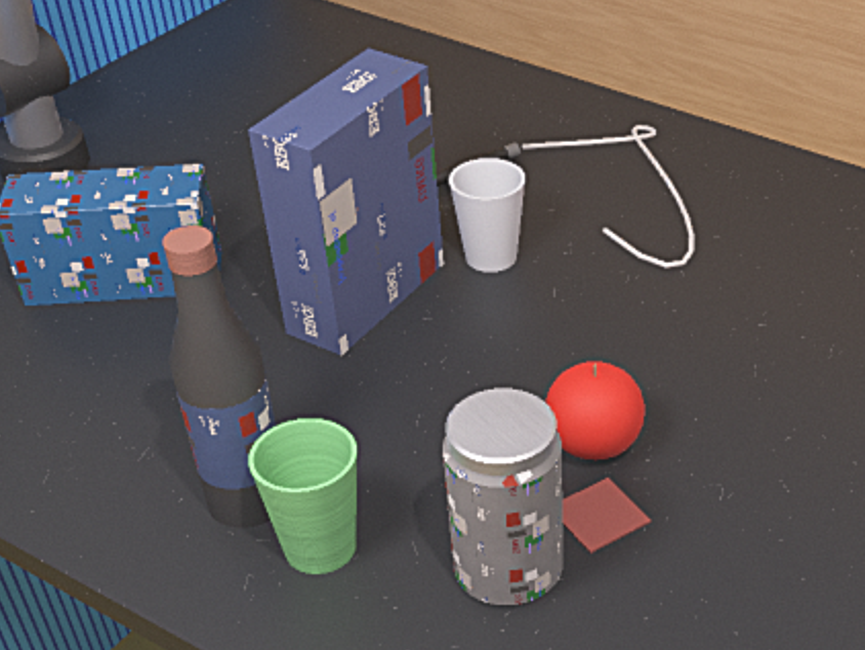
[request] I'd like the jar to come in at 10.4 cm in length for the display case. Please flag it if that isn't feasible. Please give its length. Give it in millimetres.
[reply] 149 mm.
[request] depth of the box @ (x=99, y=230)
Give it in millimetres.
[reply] 1140 mm.
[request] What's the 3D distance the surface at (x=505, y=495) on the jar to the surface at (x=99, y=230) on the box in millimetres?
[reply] 499 mm.
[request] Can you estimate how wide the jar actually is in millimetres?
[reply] 73 mm.
